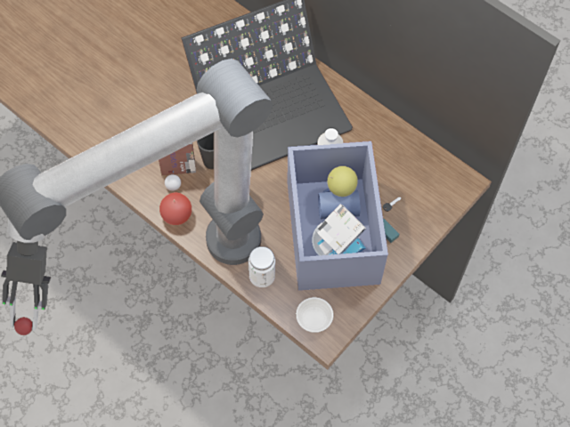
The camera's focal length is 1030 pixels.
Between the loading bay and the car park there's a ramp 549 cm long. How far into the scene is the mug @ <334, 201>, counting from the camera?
251 cm.
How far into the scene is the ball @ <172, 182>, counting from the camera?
256 cm.
